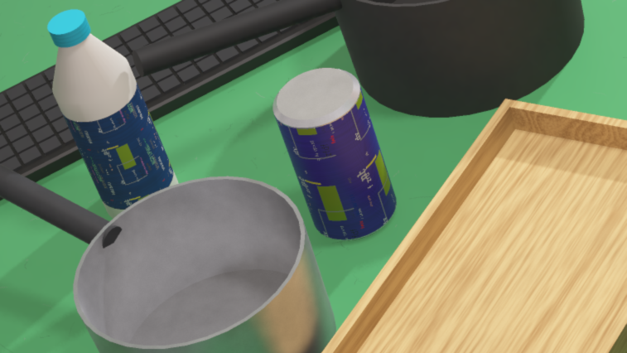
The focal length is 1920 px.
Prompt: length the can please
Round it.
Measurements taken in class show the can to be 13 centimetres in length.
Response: 13 centimetres

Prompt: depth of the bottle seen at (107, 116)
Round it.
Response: ~144 centimetres

